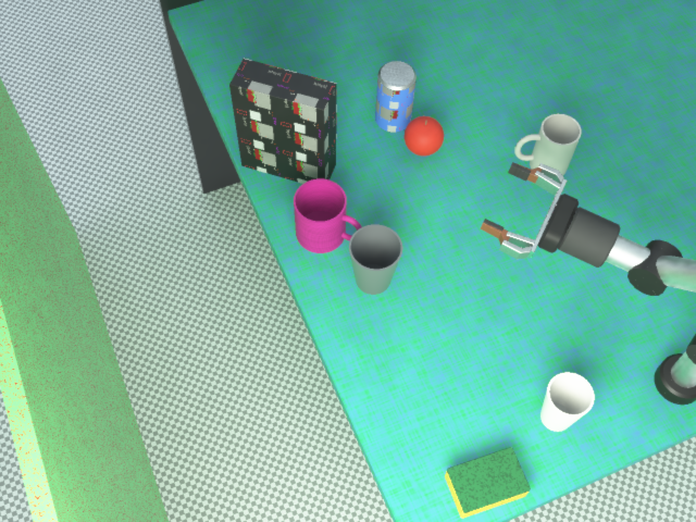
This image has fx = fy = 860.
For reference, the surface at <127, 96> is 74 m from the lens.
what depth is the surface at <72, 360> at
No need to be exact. 1.2 m.
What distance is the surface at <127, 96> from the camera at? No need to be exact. About 2.4 m, going by the photo. Is 74 m a typo?
